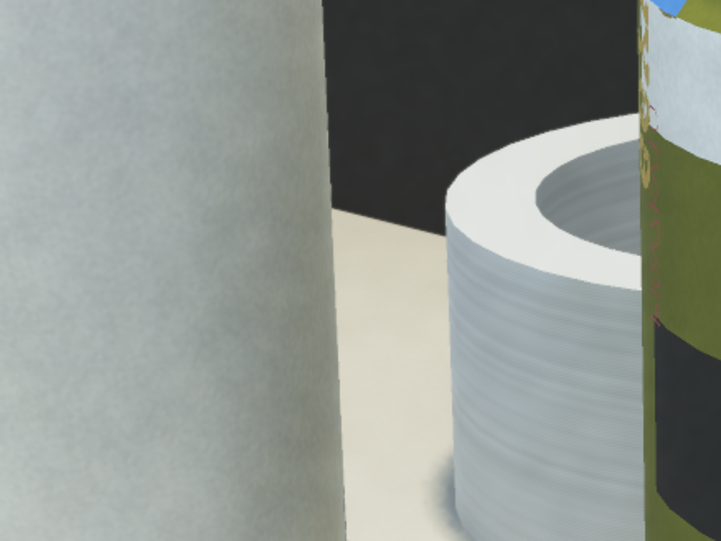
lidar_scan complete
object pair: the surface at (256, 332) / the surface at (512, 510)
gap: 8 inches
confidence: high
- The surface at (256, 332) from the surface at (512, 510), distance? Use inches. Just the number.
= 8
